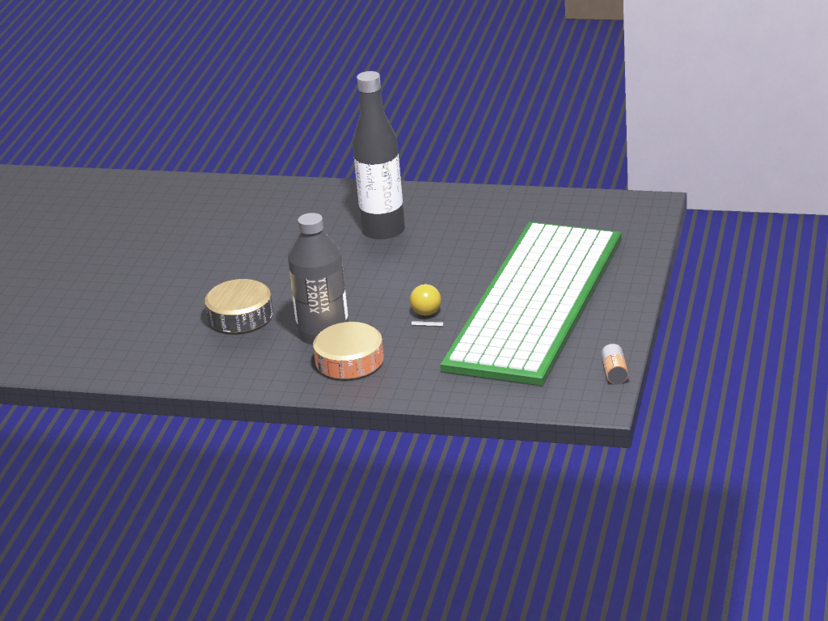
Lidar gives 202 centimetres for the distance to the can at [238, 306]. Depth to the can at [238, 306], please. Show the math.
Distance = 202.0 cm (given)
No estimate is needed, so the answer is 202.0 cm.
